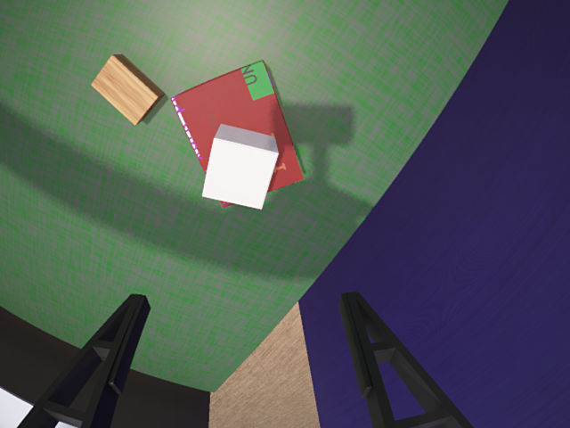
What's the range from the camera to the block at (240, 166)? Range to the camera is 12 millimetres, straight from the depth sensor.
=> Roughly 178 millimetres. The 12 millimetres figure must have the wrong number or unit.
